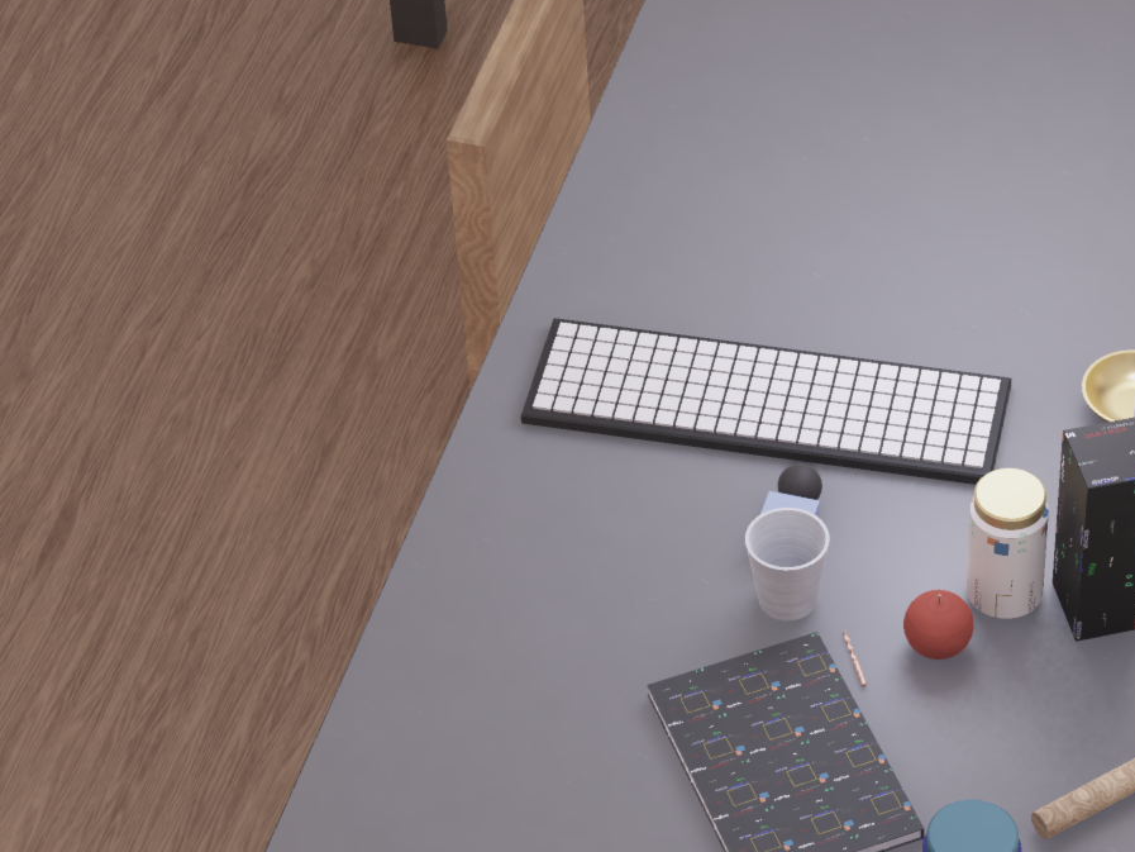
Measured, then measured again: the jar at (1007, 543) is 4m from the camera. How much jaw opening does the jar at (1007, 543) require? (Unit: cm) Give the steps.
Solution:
Distance ≈ 400.0 cm (your figure)
Edge pixels: (969, 541), (1045, 546)
Apparent size = sqrt((1045 - 969)^2 + (546 - 541)^2) = 76 px
Focal length ≈ 3660 px
Real size = distance * apparent size / focal length = 400.0 * 76 / 3660 = 8.3 cm
